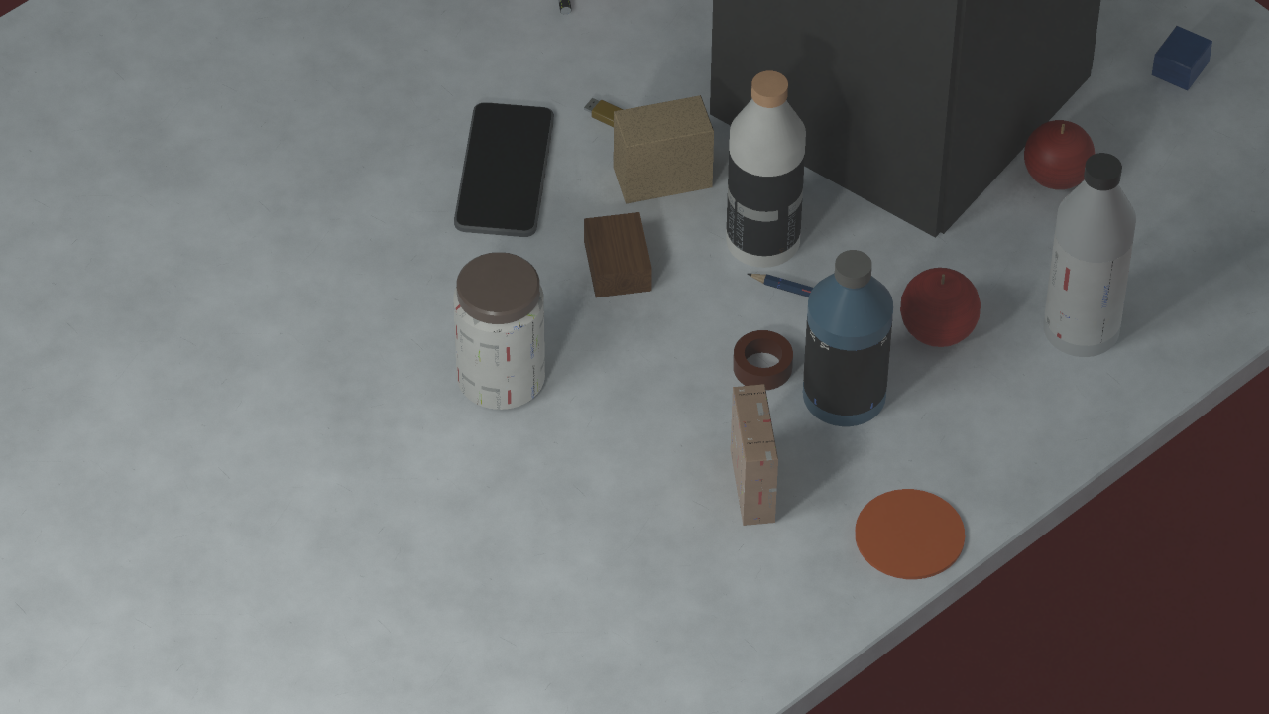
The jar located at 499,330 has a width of 7 centimeters.
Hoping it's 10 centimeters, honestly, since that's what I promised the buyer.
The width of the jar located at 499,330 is 7 centimeters.
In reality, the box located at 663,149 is 9 centimeters wide.
